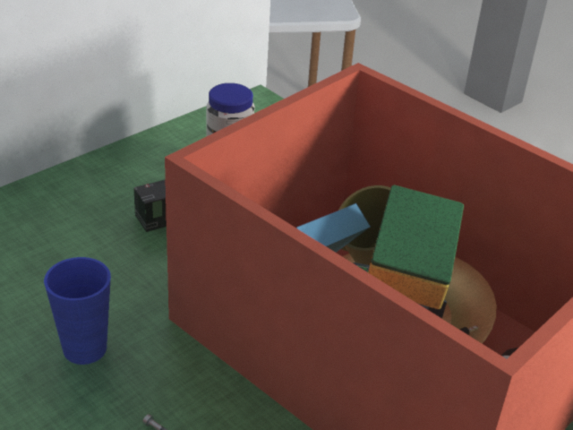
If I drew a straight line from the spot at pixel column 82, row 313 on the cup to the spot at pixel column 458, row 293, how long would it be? 16 in
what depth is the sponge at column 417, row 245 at 33.6 in
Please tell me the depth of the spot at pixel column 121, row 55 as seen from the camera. 49.1 in
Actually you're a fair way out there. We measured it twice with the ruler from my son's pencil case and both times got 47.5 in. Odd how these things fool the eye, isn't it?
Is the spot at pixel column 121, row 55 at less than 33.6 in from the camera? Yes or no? no
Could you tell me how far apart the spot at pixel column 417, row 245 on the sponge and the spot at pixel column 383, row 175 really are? 10.3 in
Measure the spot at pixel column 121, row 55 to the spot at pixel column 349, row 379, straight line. 23.4 in
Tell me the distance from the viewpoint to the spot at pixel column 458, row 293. 38.6 in
